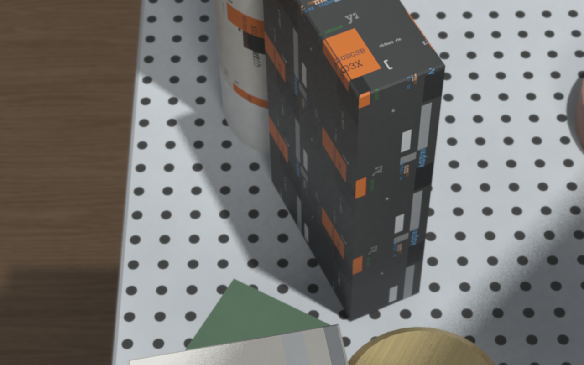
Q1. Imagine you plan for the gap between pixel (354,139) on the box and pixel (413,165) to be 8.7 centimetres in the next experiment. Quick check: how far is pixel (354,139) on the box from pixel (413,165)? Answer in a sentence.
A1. From pixel (354,139) on the box to pixel (413,165) it is 4.1 centimetres.

